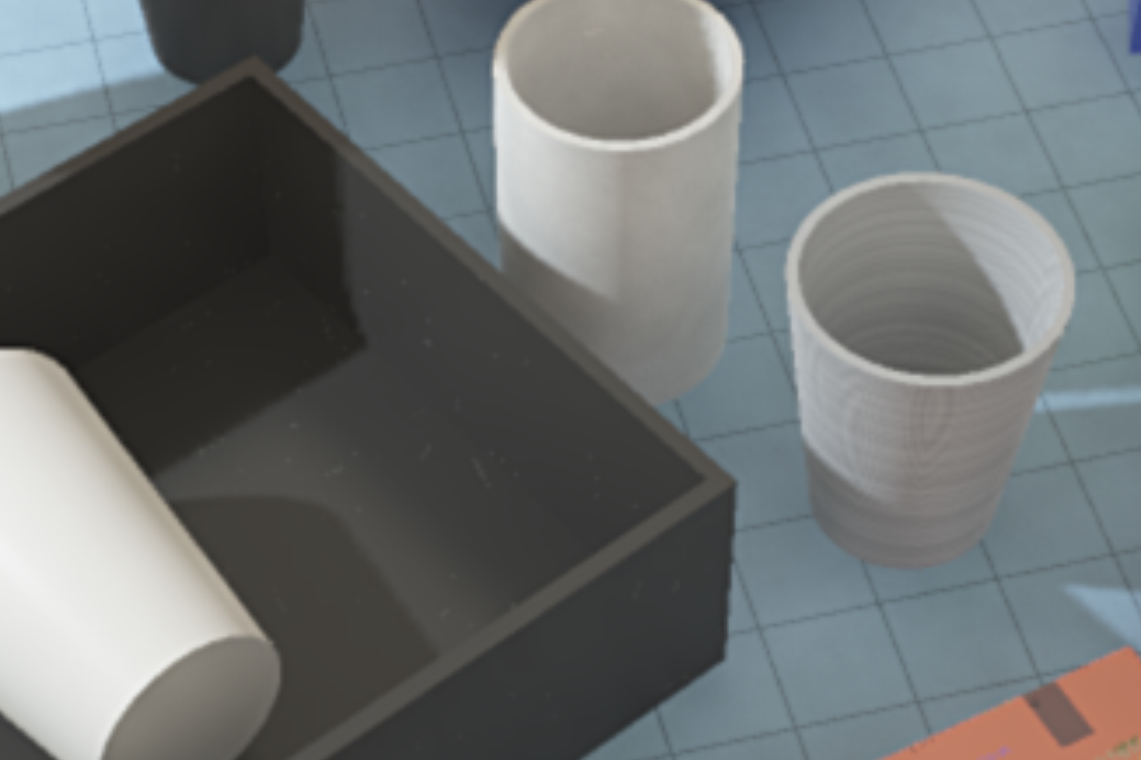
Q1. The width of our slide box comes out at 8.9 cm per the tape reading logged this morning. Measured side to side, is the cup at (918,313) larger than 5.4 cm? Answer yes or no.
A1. yes

